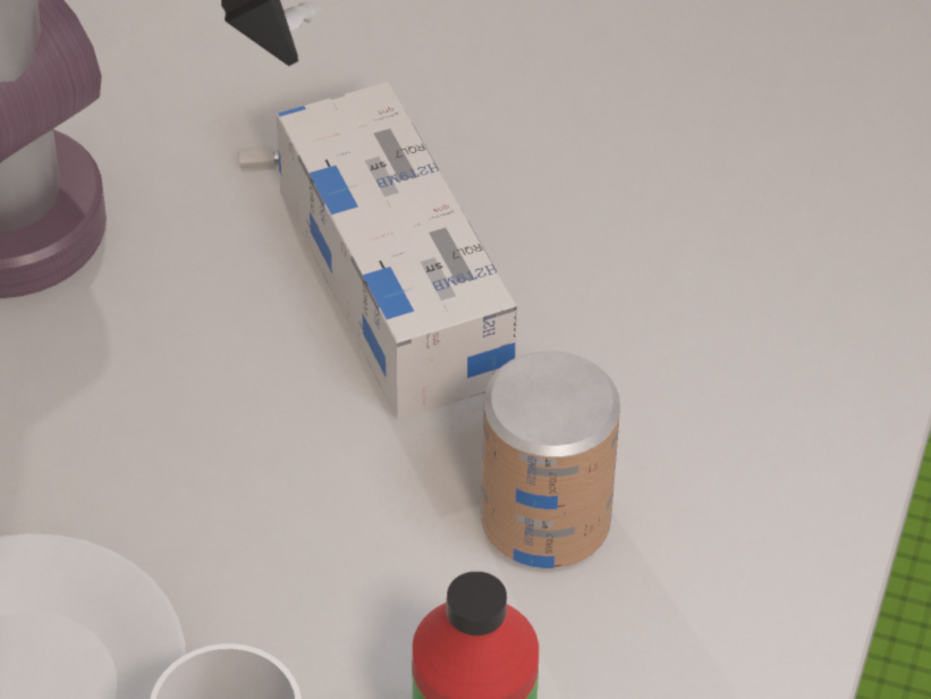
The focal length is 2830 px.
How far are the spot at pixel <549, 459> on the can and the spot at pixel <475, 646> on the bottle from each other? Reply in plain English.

Close to 0.15 m.

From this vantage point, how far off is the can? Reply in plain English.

1.51 m, roughly.

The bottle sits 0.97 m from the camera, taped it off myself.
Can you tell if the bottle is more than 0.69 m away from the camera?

Yes

